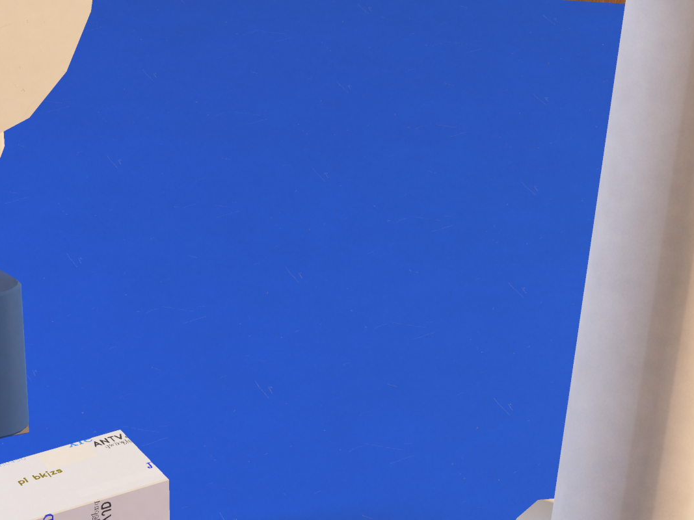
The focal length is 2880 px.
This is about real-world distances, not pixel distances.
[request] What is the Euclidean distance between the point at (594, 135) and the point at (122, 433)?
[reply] I get 0.7 m.
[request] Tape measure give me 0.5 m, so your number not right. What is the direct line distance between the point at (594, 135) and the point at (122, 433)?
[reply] Using the given value, 0.5 m.
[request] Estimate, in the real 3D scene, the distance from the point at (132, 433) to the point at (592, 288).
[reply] Straight line: 0.4 m.
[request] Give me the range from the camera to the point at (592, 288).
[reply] It's 1.1 m away.
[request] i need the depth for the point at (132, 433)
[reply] It's 1.4 m away.
